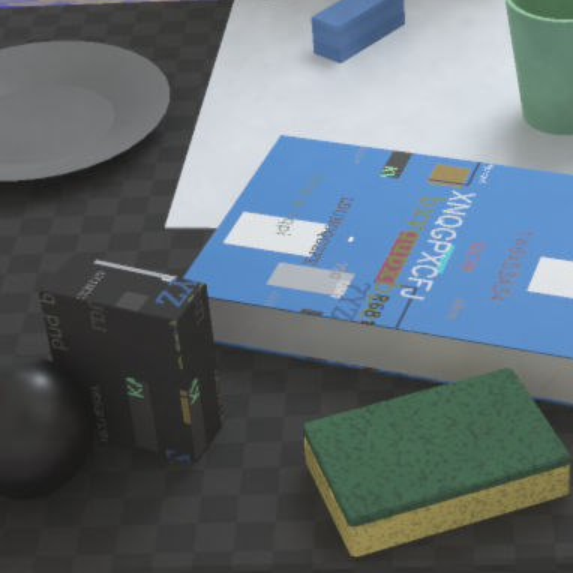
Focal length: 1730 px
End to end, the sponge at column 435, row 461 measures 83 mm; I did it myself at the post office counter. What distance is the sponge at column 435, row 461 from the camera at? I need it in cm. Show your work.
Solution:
Real size ≈ 8.3 cm (given)
Edges: (321, 492), (549, 425)
Size in pixels = sqrt((549 - 321)^2 + (492 - 425)^2) = 238 px
Distance = focal length * real size / size in pixels = 1730 * 8.3 / 238 = 60.3 cm
